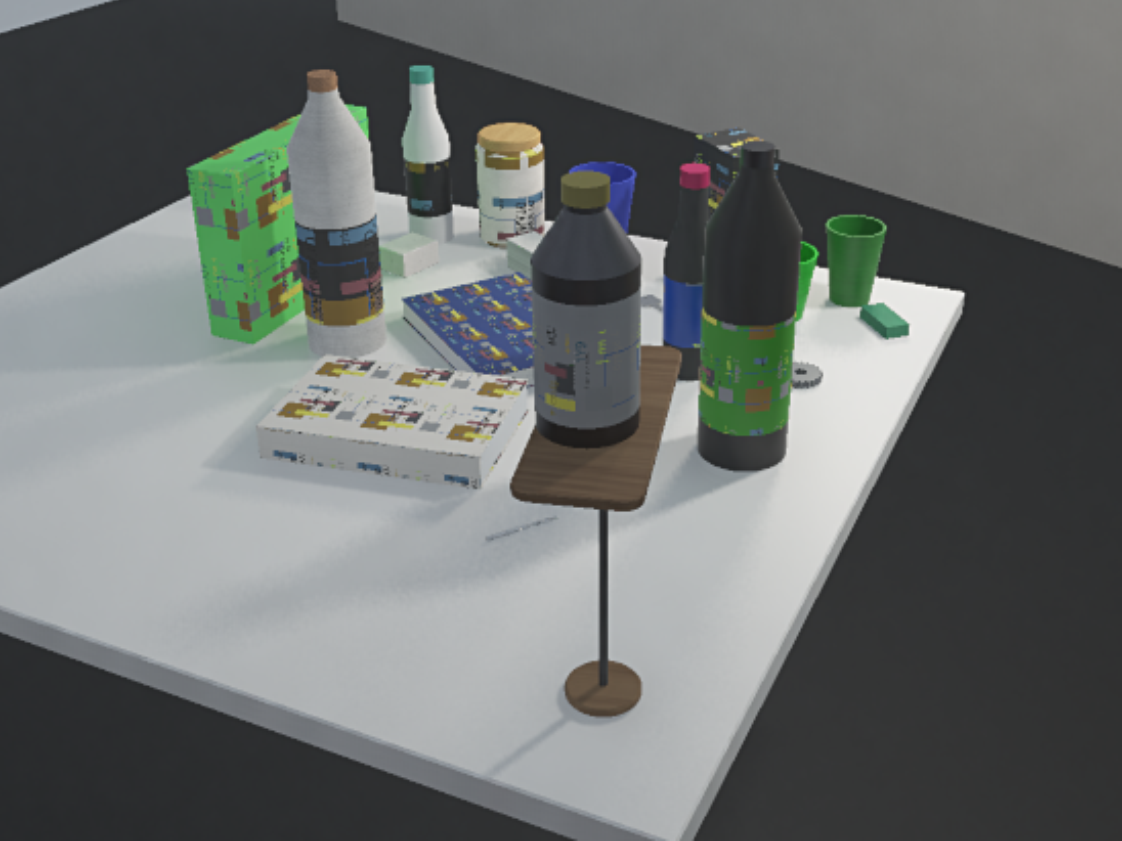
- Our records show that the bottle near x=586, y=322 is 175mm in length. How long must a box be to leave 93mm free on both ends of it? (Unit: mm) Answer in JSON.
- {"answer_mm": 361}
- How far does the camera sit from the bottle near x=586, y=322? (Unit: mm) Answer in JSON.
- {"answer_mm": 820}
